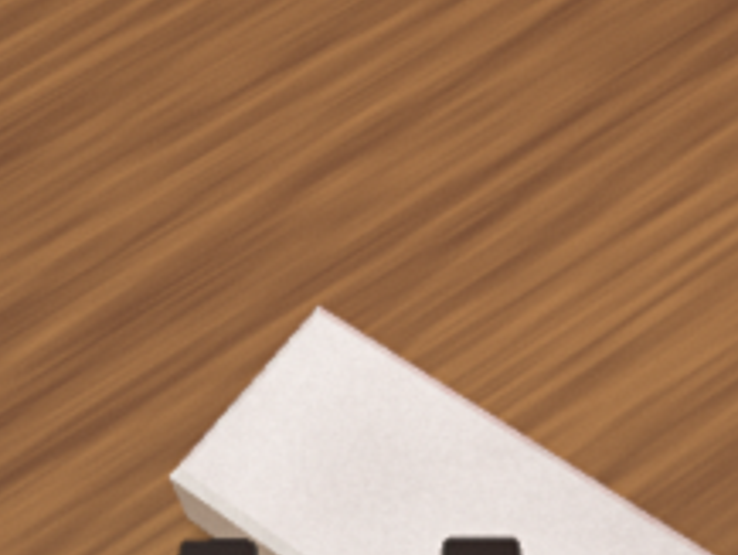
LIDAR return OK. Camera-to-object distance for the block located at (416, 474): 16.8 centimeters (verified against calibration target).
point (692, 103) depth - 21 centimeters
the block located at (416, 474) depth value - 16.8 centimeters
